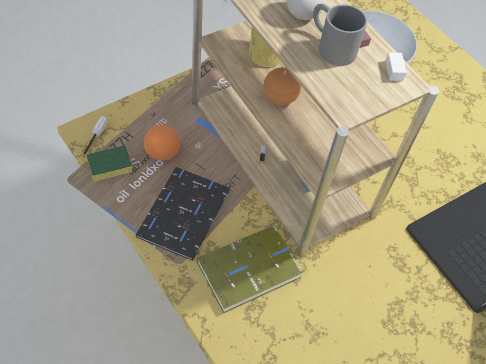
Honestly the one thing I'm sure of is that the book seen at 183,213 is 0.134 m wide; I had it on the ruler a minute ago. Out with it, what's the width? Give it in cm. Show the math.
Real size = 13.4 cm (from the question)
There's nothing to calculate: the width is 13.4 cm.
